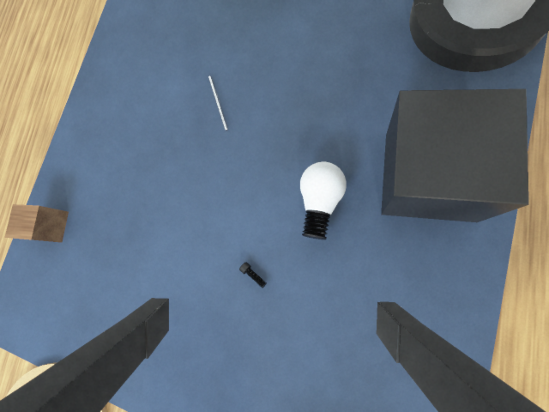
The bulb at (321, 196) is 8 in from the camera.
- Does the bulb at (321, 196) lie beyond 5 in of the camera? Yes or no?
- yes
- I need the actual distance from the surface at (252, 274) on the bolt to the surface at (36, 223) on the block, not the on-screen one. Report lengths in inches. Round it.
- I get 7 in.
